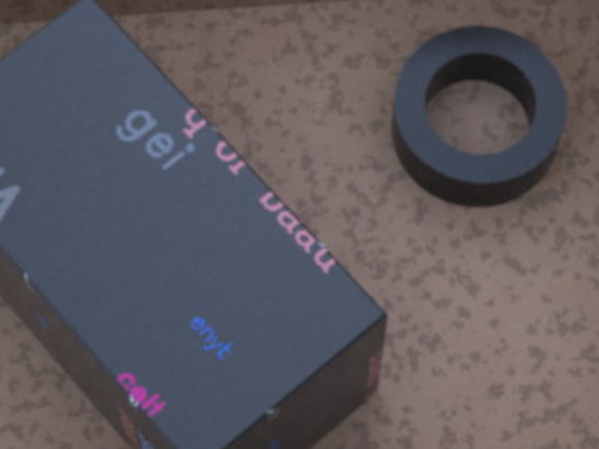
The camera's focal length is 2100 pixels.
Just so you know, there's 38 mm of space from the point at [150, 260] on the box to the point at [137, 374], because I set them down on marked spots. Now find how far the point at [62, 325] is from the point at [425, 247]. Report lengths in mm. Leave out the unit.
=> 156
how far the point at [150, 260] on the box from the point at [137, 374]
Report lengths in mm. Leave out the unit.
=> 38
